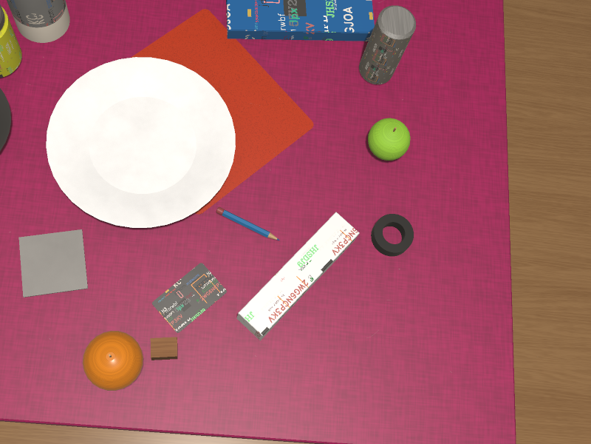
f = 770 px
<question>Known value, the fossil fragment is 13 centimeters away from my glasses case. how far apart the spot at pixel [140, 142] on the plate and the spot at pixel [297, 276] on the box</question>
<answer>Around 29.3 centimeters.</answer>
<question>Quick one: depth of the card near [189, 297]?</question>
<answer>Around 101.9 centimeters.</answer>
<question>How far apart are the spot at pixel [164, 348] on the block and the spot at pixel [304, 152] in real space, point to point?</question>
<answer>Around 34.4 centimeters.</answer>
